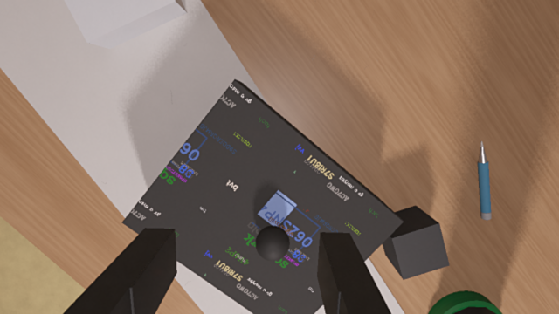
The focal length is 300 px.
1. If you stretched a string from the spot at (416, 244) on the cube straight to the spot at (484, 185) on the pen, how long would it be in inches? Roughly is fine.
Close to 4 in.
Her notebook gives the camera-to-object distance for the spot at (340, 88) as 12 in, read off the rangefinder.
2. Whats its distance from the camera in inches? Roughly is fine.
That's 12 in.
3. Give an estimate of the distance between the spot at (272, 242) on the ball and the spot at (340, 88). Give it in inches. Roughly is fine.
7 in
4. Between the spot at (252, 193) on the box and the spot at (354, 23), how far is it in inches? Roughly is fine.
I get 8 in.
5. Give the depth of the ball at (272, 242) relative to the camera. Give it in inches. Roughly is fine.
The depth is 9 in.
